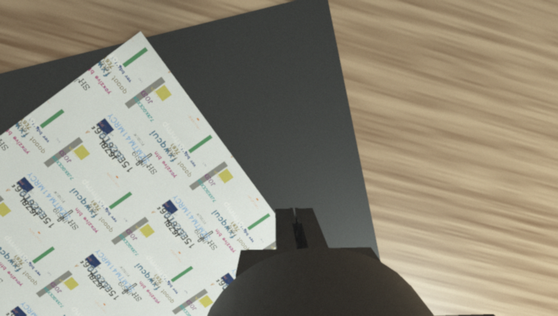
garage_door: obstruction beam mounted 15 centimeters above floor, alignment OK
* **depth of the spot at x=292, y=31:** 22 centimeters.
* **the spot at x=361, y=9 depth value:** 22 centimeters.
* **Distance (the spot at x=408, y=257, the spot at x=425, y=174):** 7 centimeters.
